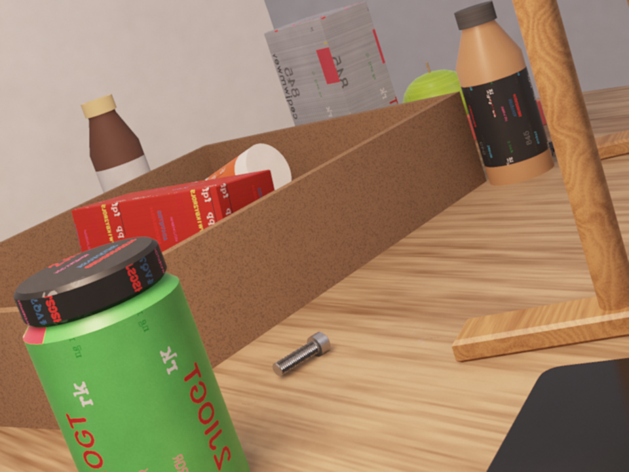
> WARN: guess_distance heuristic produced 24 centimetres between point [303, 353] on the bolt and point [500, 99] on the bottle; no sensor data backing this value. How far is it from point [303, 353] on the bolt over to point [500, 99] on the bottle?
roughly 31.3 centimetres
